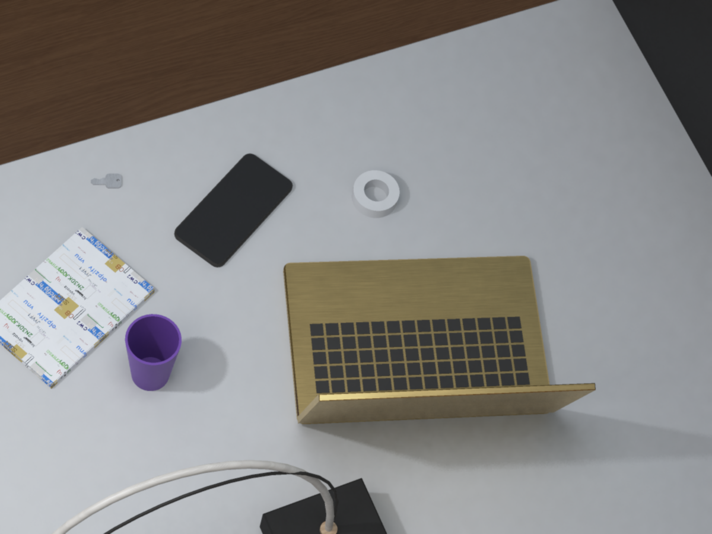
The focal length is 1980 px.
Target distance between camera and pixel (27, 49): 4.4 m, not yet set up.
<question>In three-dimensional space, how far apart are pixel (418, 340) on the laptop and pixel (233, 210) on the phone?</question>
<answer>About 0.29 m</answer>
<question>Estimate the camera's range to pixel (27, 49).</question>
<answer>About 3.35 m</answer>
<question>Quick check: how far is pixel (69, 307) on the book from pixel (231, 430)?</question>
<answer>About 0.25 m</answer>
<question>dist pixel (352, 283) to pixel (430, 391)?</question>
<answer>About 0.3 m</answer>
